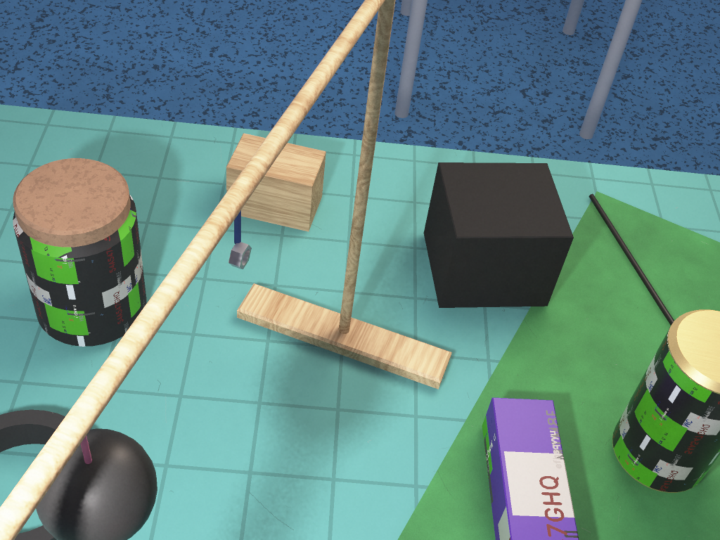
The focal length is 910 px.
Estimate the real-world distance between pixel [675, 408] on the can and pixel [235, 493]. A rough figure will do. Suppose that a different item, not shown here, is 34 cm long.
Approx. 28 cm
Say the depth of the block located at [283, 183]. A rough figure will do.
Approx. 72 cm
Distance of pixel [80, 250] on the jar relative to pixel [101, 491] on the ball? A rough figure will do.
Approx. 32 cm
